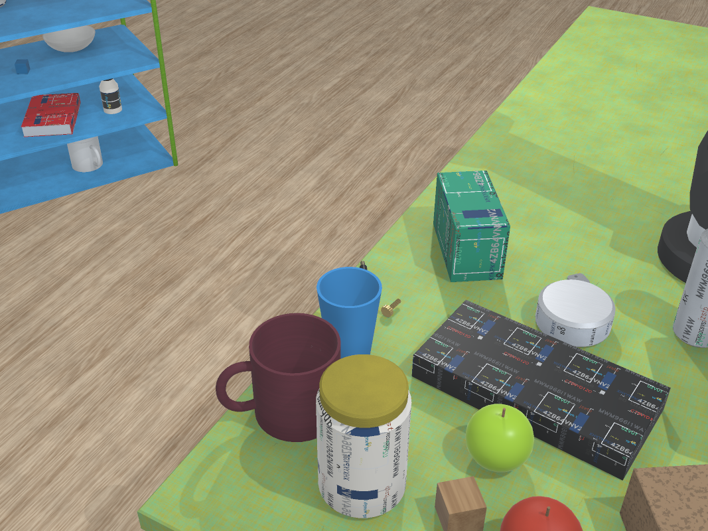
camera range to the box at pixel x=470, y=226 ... 1000mm
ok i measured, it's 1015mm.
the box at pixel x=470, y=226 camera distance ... 1015mm
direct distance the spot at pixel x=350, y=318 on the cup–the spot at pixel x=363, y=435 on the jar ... 198mm
